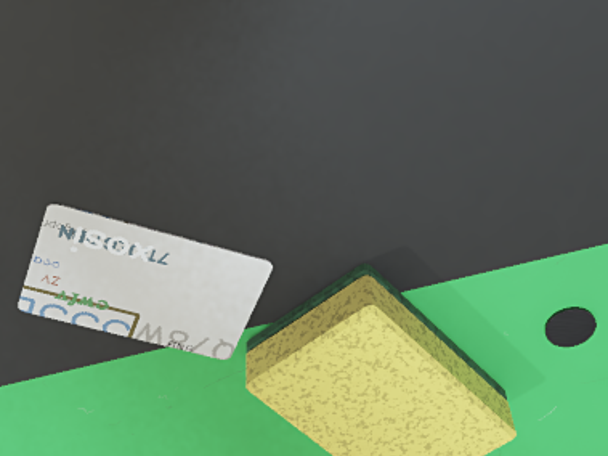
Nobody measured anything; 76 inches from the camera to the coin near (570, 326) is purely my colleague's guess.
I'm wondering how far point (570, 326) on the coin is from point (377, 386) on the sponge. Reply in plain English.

My estimate is 3.3 inches.

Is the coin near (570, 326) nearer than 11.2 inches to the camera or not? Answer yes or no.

No.

